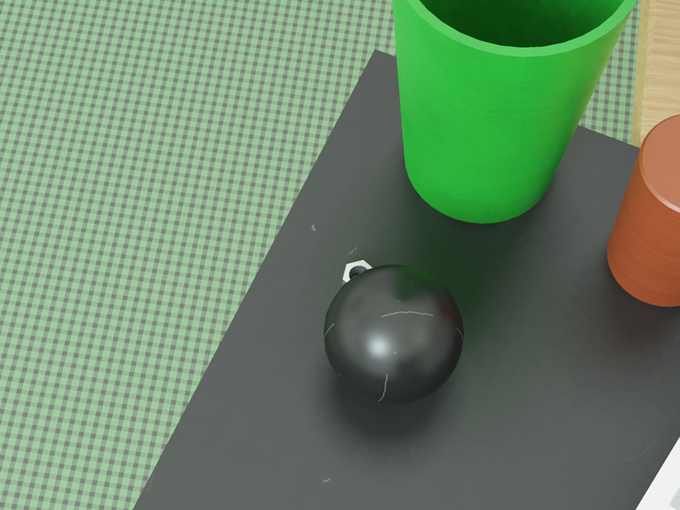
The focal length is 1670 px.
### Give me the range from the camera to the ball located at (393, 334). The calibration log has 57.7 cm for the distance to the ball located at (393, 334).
57.7 cm

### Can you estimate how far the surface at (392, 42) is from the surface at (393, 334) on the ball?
101.4 cm

